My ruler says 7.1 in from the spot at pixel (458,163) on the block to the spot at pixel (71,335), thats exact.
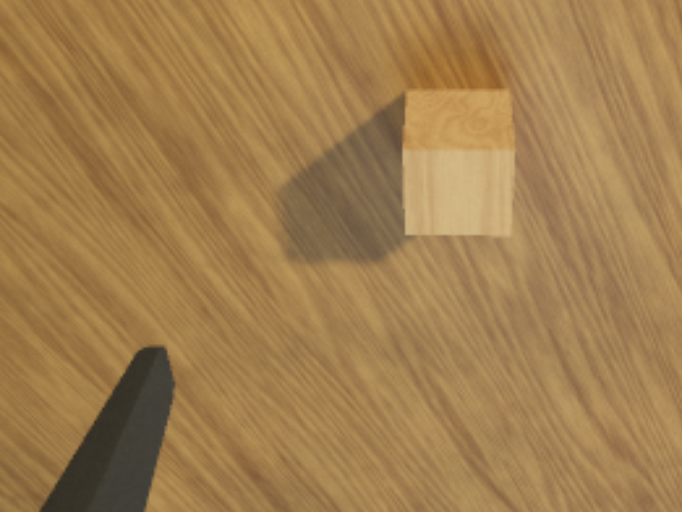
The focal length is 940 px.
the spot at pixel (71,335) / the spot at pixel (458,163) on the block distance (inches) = 7.1
